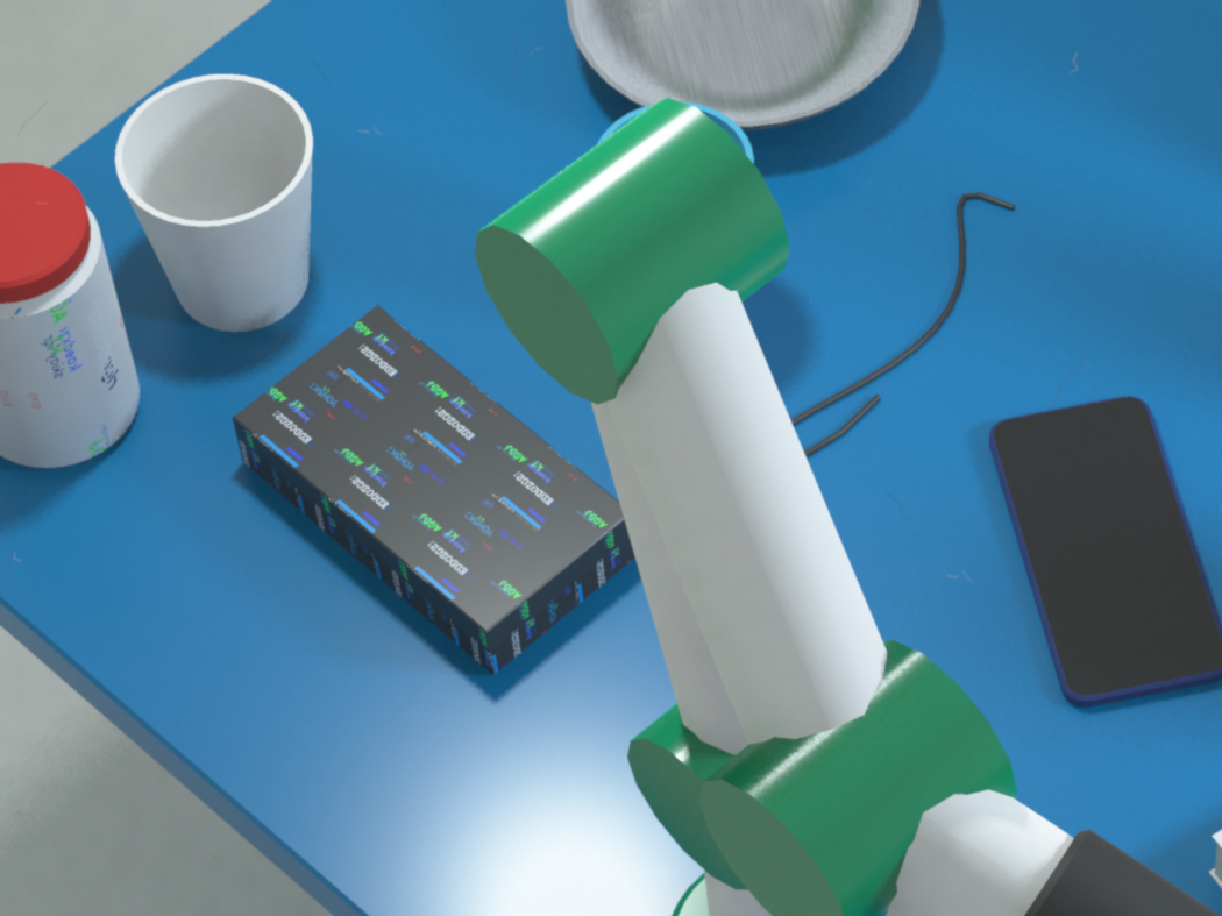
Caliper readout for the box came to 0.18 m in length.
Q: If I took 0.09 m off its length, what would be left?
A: 0.09 m.
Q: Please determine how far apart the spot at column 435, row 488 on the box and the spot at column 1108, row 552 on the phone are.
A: 0.31 m.
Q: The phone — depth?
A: 2 m.
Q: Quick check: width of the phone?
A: 0.08 m.
